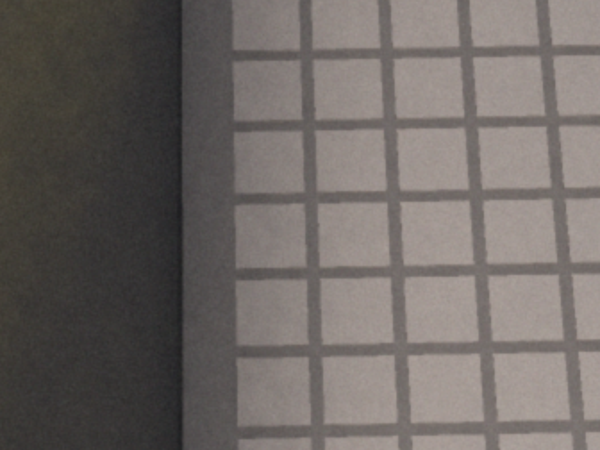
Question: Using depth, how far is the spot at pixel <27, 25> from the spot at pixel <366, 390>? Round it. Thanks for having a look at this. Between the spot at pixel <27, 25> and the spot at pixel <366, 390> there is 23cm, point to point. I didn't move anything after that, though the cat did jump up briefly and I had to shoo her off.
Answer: 23cm

